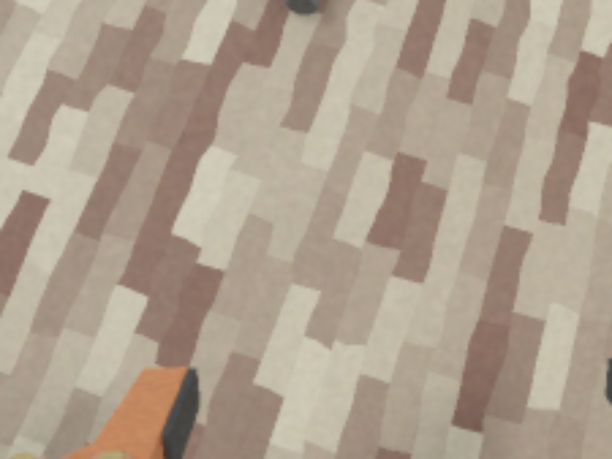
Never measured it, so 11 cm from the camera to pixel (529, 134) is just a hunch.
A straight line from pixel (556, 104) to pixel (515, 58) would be 2 cm long.
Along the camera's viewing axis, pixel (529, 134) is 24 cm out.
